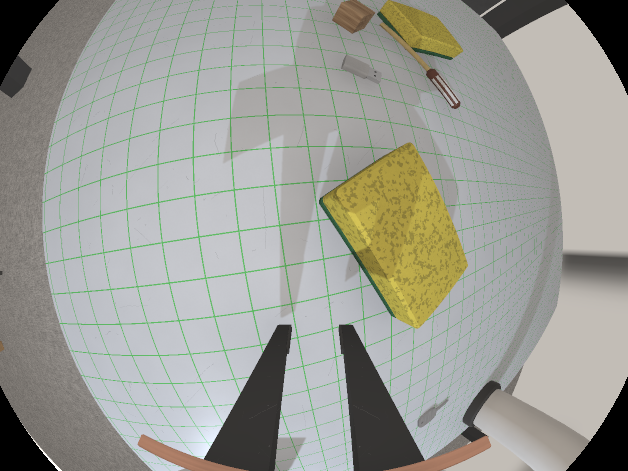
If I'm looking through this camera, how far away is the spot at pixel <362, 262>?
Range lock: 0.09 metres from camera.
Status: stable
0.09 metres
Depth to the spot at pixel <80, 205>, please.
0.057 metres
